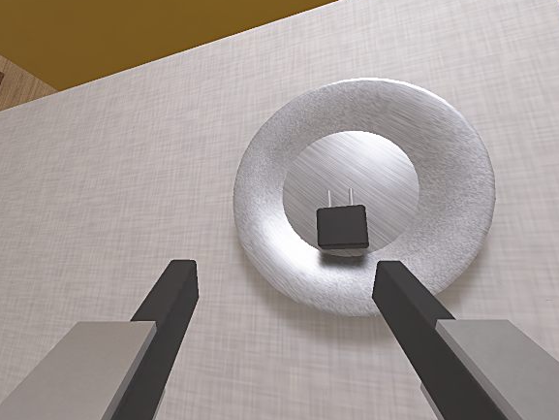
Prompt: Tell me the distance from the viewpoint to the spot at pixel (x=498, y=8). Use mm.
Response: Approximately 247mm.

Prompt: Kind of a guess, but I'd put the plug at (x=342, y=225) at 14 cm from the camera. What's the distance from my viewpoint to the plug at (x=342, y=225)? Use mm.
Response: The camera is 213mm from the plug at (x=342, y=225).

